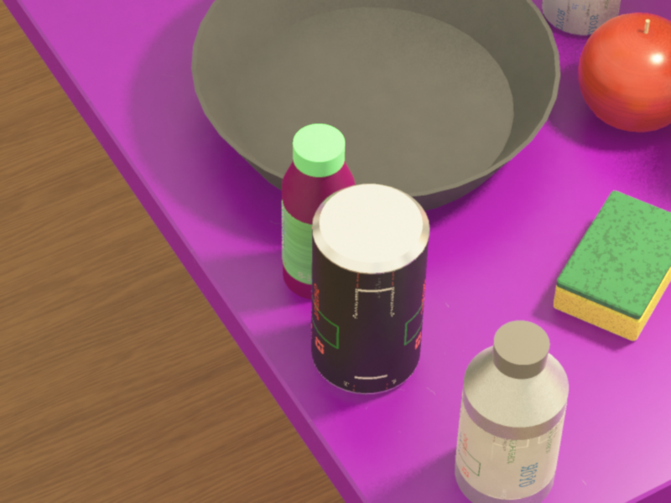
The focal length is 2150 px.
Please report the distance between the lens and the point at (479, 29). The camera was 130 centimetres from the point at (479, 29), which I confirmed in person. 130 centimetres
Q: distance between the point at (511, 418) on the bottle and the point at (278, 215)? around 24.2 centimetres
